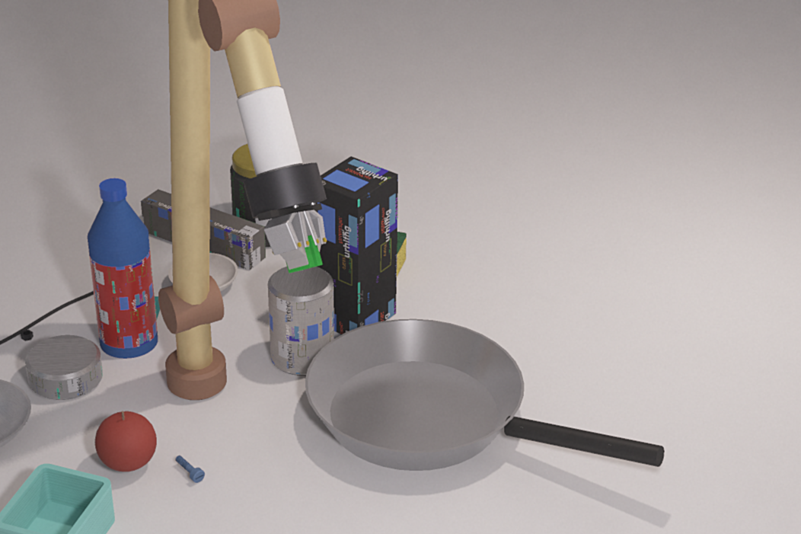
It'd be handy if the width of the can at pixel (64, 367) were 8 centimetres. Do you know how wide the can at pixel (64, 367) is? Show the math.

Distance from the camera ≈ 176.5 cm
Opposite edges: (26, 372), (101, 362)
Apparent size = √((101 - 26)² + (372 - 362)²) = 76 px
Focal length ≈ 1570 px
Actual size = distance from the camera × apparent size / focal length = 176.5 × 76 / 1570 = 8.5 cm
